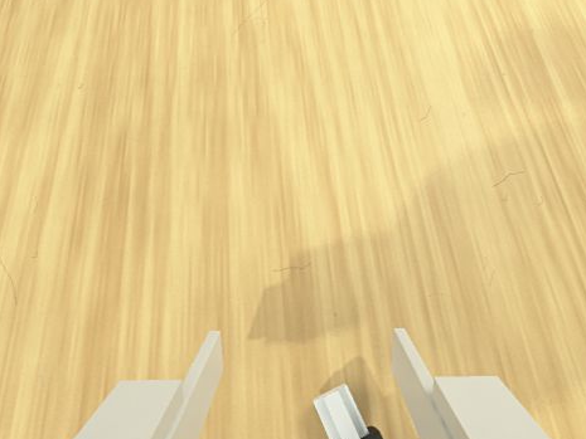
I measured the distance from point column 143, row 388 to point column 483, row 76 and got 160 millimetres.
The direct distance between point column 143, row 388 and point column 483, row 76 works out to 160 millimetres.
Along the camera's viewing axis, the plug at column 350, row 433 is 87 millimetres out.
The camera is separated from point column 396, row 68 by 144 millimetres.
